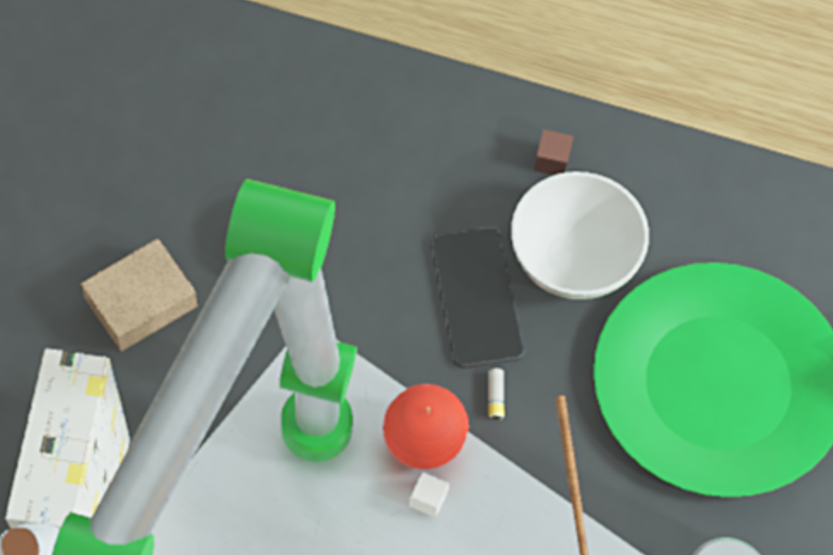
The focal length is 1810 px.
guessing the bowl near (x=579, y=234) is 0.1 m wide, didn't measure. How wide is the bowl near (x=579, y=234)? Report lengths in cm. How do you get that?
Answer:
Distance from the camera ≈ 185.9 cm
Edges: (533, 188), (626, 281)
Span in pixels = √((626 - 533)² + (281 - 188)²) = 132 px
Real span = distance from the camera · span in pixels / focal length = 185.9 · 132 / 1810 = 13.6 cm
